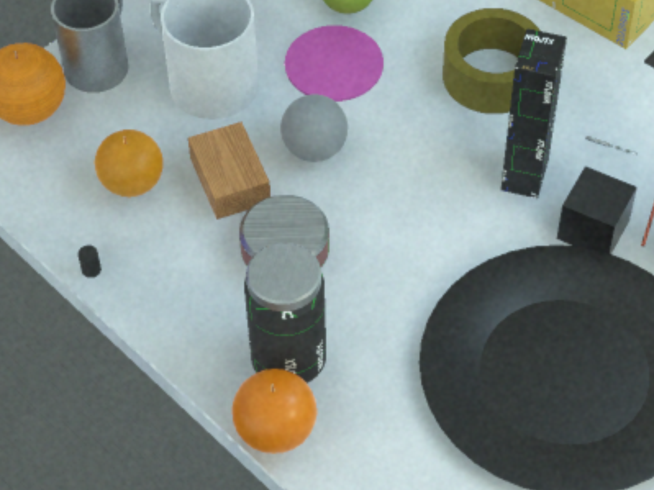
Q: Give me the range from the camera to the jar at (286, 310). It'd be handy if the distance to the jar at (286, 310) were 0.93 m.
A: It's 1.41 m away.
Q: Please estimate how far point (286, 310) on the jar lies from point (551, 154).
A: Estimated: 0.39 m.
